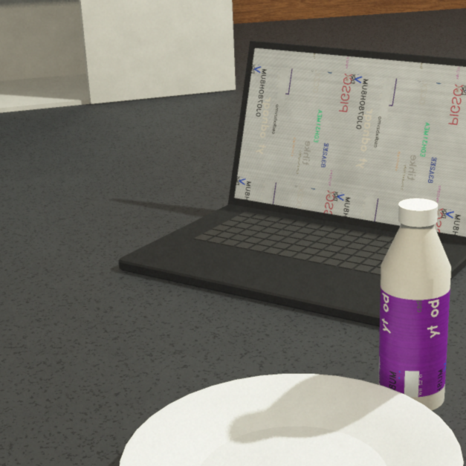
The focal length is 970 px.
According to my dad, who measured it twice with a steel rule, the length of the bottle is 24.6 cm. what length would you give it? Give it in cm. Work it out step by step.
Real span ≈ 24.6 cm (as stated)
So the length is 24.6 cm.
